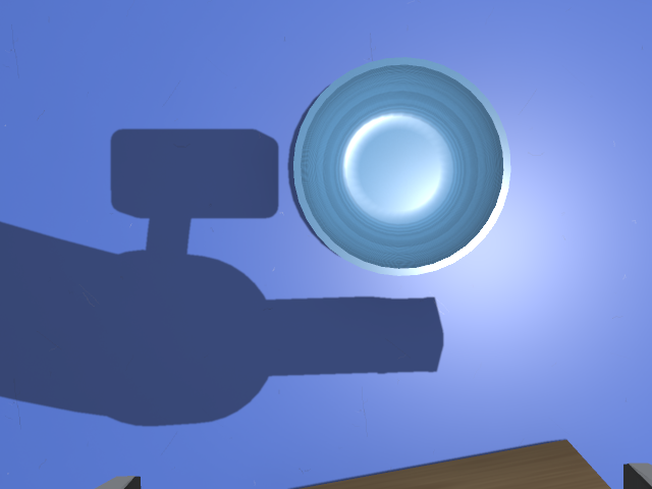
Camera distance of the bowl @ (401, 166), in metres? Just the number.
0.253
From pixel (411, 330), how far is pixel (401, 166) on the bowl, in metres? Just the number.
0.074
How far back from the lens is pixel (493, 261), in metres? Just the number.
0.257
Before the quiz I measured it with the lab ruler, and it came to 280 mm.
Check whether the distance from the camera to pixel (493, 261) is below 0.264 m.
No
